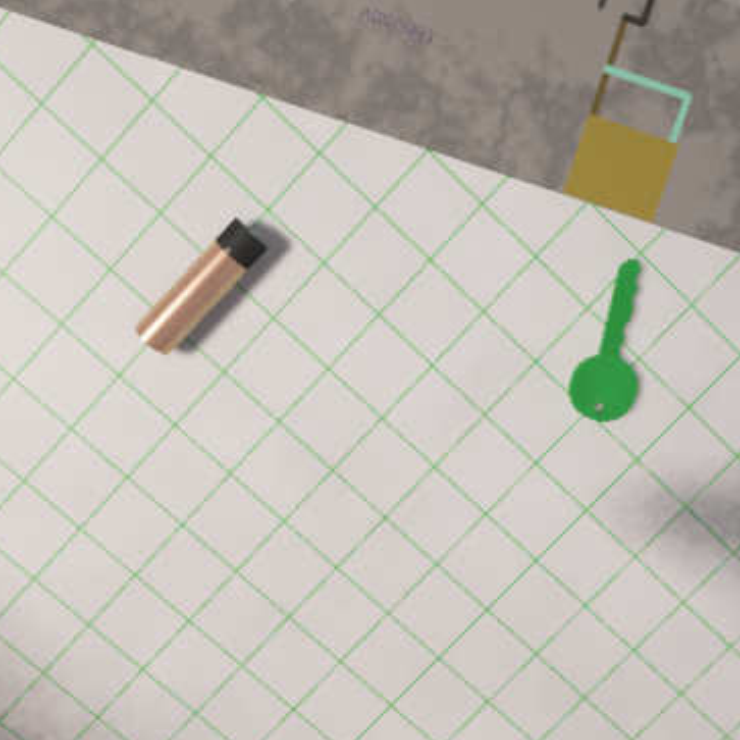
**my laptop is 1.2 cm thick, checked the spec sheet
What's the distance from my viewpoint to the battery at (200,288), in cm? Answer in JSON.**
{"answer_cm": 23.2}

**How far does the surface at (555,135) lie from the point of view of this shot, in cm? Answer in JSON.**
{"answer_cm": 23.9}

